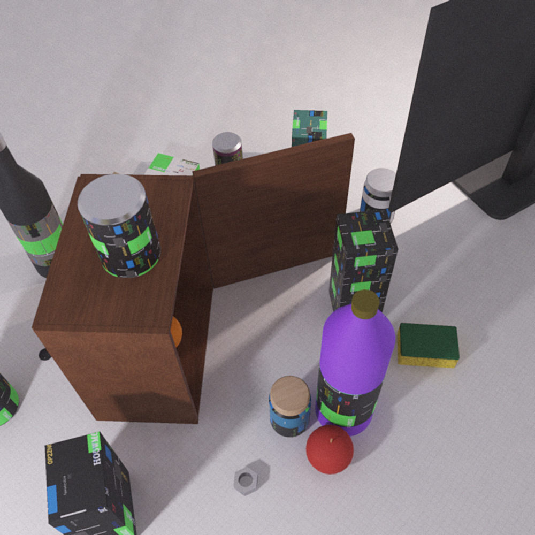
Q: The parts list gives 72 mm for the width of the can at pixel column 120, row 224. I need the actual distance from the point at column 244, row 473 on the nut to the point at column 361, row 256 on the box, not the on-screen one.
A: Roughly 352 mm.
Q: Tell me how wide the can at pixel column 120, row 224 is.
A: 72 mm.
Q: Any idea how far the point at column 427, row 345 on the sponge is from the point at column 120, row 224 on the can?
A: Roughly 532 mm.
